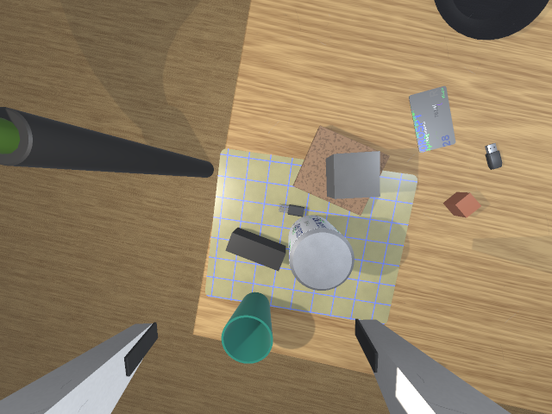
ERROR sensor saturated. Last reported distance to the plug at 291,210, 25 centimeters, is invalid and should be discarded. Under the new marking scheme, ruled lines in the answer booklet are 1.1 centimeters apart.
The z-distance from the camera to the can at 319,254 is 25 centimeters.
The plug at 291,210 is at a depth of 34.5 centimeters.
